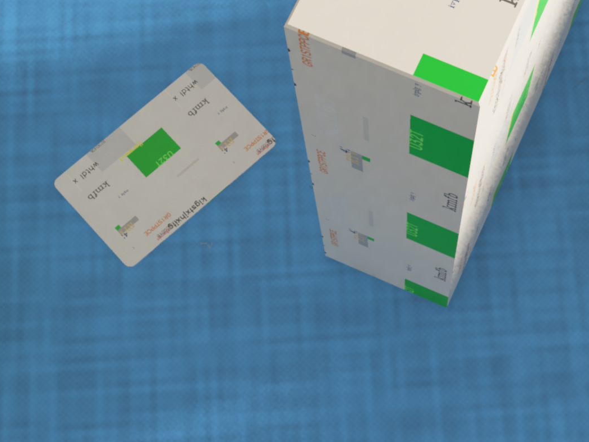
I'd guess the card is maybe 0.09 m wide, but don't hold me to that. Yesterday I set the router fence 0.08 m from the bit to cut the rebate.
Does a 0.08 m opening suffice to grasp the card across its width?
Yes.

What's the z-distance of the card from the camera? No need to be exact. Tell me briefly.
Roughly 0.58 m.

